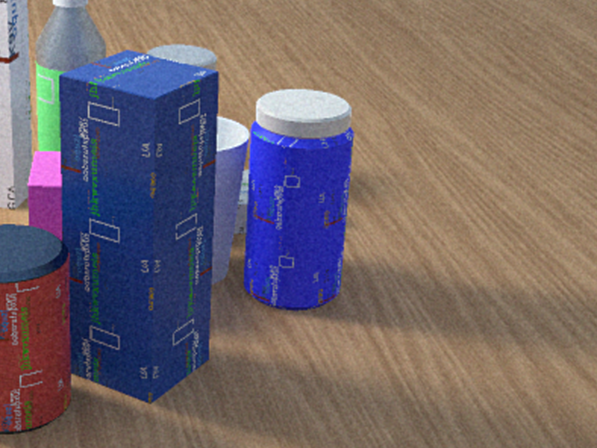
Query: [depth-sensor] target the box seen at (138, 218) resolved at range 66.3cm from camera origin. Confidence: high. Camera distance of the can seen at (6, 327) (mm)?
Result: 640
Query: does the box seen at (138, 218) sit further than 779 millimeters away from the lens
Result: No.
